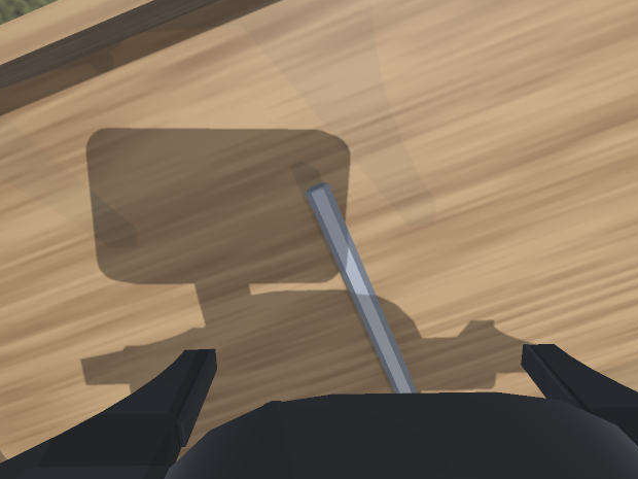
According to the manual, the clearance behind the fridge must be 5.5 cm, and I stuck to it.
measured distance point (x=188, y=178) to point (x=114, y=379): 6.9 cm
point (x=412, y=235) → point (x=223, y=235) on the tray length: 5.3 cm
